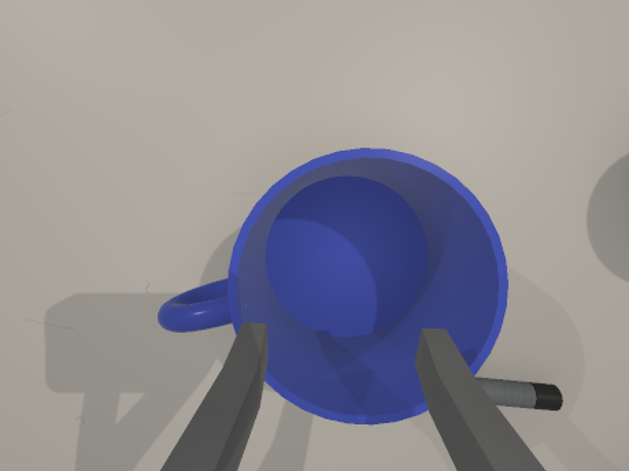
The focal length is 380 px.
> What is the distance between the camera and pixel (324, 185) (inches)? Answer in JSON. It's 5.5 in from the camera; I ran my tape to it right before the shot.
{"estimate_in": 5.5}
